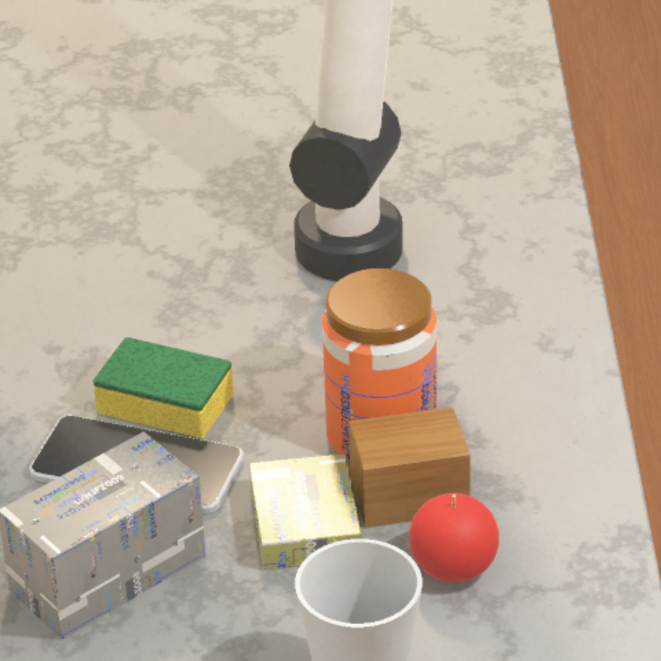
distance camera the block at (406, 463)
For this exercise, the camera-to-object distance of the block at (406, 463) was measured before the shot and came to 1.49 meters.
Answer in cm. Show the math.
Distance ≈ 149.0 cm, as given
So the depth is 149.0 cm.
